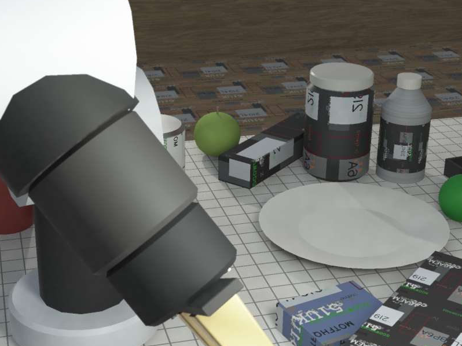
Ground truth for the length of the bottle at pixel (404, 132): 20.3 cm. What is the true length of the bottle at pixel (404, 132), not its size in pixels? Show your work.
Actual size = 20.3 cm (given)
No estimate is needed, so the answer is 20.3 cm.
